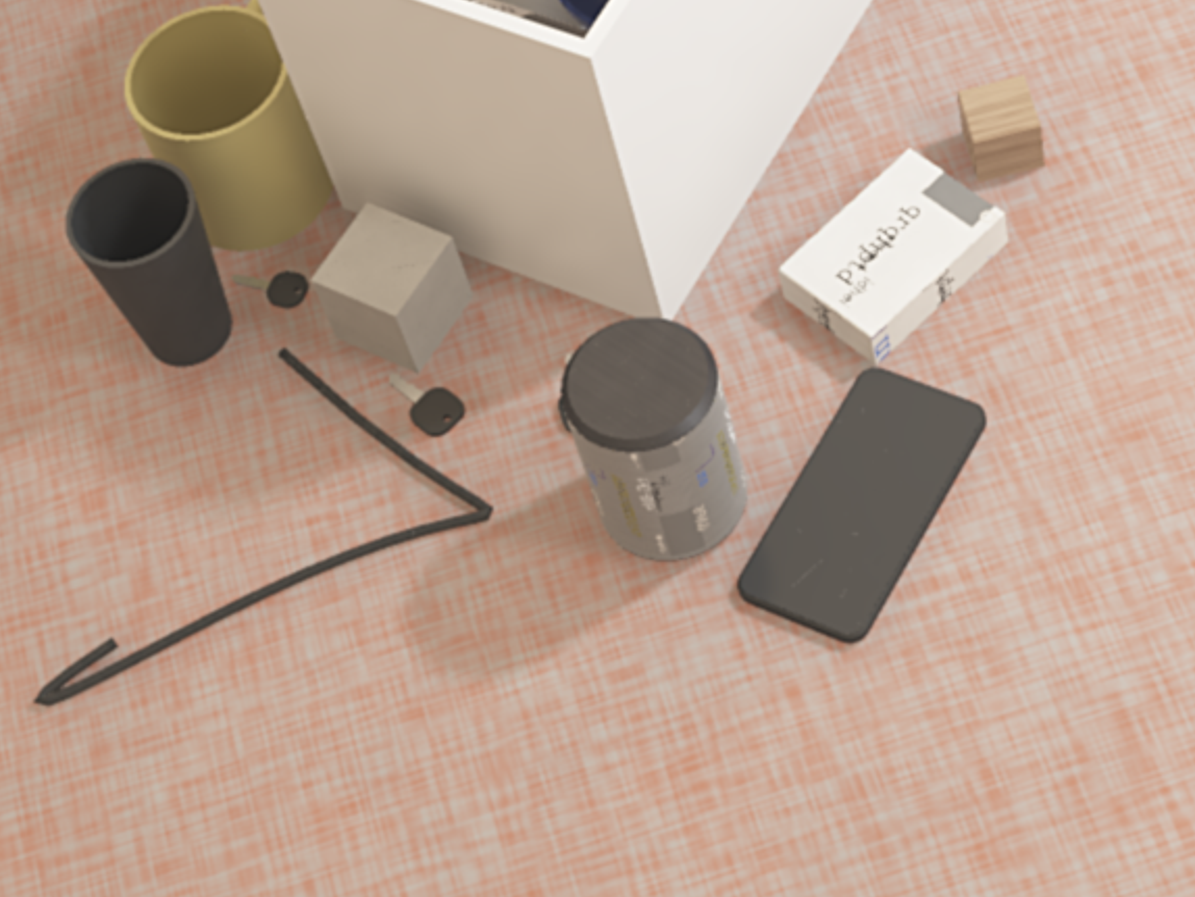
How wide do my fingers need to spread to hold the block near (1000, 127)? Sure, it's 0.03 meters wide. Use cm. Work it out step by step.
Actual size ≈ 3.0 cm (given)
There's nothing to calculate: the width is 3.0 cm.
